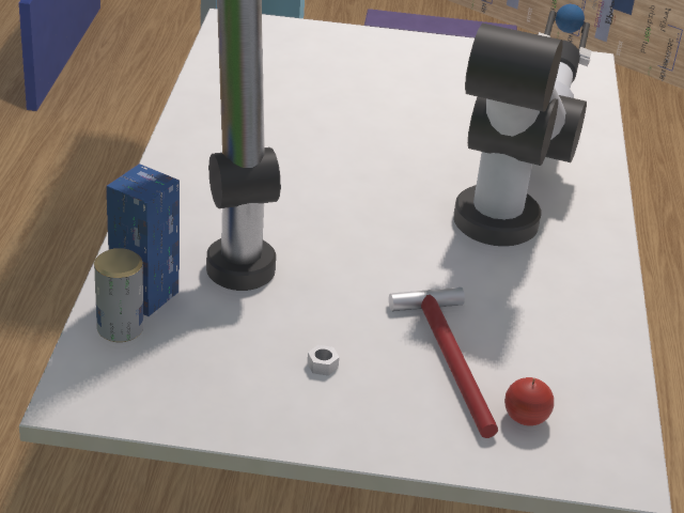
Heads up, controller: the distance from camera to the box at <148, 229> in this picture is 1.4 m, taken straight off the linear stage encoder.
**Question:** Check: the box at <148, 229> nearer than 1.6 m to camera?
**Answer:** yes

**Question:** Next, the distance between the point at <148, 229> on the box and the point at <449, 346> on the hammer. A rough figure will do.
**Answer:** 0.4 m

